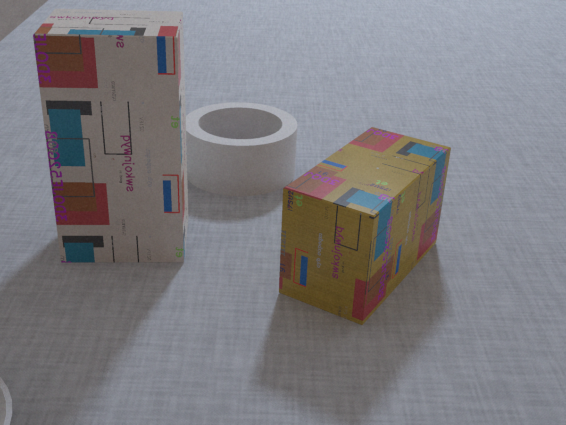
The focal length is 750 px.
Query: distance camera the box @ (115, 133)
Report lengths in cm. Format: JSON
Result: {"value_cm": 50.7}
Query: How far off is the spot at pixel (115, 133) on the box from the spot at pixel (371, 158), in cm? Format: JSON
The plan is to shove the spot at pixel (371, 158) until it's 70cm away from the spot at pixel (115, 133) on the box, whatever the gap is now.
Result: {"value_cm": 17.9}
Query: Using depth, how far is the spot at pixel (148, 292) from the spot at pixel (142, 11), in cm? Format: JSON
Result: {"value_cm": 19.7}
